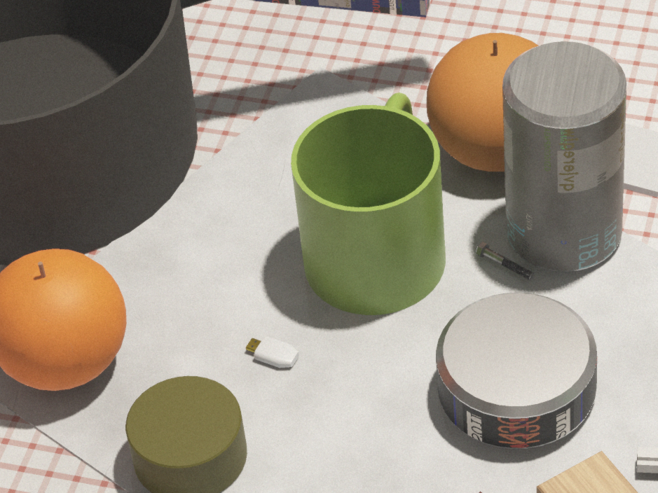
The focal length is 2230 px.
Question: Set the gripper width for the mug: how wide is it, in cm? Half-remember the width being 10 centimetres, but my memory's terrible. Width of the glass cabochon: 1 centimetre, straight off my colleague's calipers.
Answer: 8 centimetres.

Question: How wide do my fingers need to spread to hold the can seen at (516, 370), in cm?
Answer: 8 centimetres.

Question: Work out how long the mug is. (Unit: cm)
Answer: 12 centimetres.

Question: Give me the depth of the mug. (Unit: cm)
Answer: 119 centimetres.

